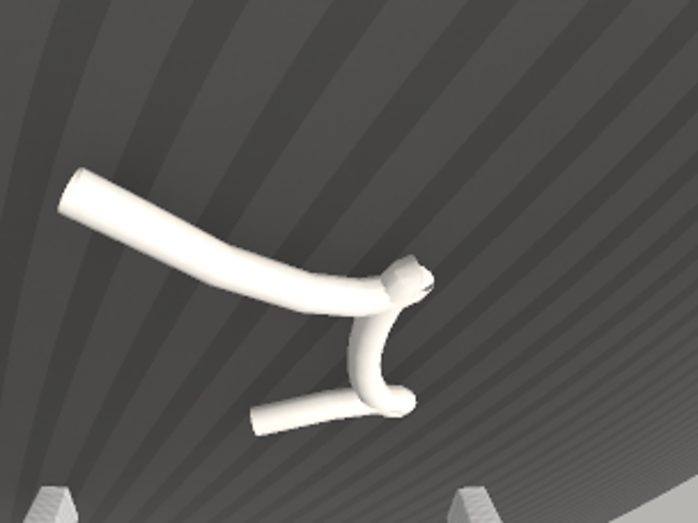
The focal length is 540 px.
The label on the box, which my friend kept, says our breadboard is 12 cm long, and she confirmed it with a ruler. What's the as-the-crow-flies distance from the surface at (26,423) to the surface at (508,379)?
Measured in 3D, the distance from the surface at (26,423) to the surface at (508,379) is 9.6 cm.

